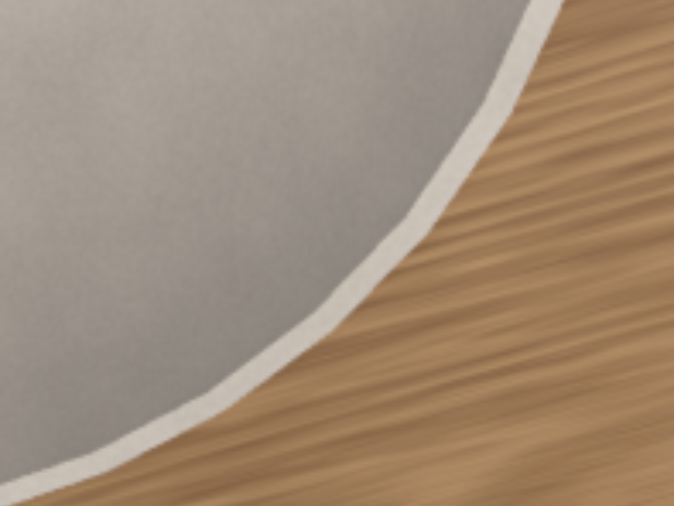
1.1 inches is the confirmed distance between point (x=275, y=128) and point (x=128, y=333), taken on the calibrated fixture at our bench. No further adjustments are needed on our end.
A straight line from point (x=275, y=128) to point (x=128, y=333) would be 1.1 inches long.
